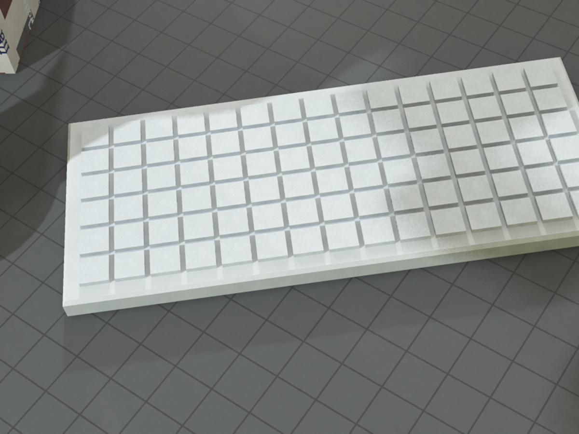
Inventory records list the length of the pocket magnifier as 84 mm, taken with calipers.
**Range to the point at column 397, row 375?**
476 mm

